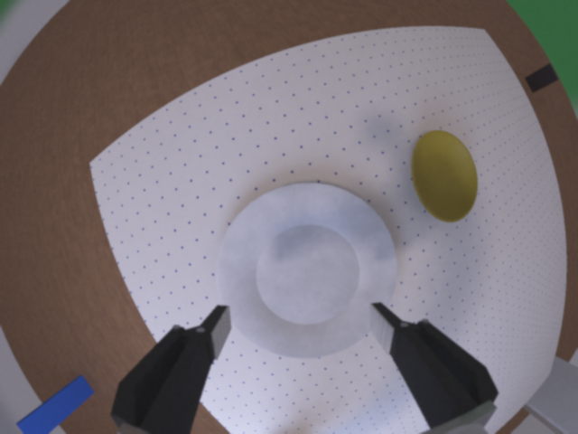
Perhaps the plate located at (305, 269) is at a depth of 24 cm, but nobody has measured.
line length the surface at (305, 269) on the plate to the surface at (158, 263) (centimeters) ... 20
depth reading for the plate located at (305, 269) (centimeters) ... 26
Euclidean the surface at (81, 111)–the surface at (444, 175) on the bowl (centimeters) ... 191
